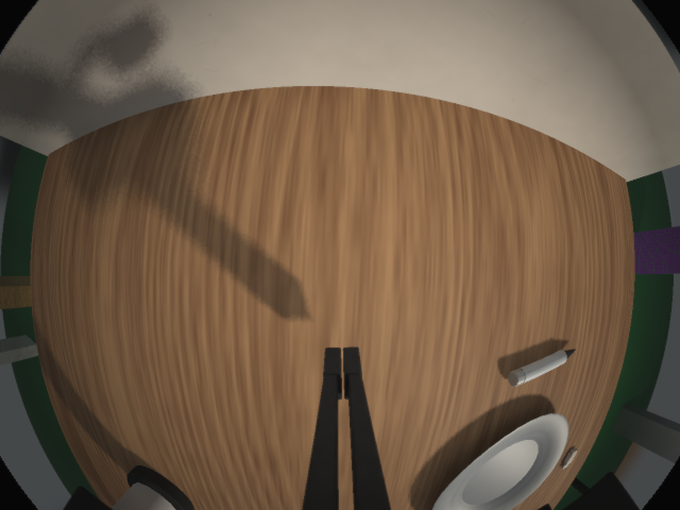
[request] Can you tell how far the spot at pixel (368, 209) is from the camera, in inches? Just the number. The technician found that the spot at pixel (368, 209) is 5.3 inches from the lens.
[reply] 5.3
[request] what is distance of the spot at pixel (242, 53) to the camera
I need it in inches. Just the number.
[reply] 4
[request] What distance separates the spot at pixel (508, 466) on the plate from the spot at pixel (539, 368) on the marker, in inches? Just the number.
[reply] 4.3
